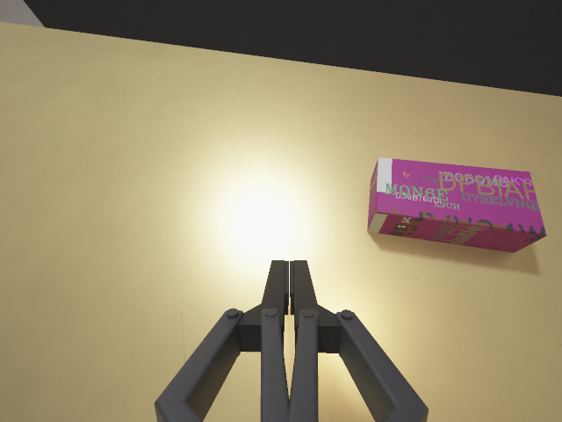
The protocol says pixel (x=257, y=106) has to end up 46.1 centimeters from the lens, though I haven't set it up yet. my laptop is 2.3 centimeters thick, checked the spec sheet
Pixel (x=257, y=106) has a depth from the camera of 27.1 centimeters.
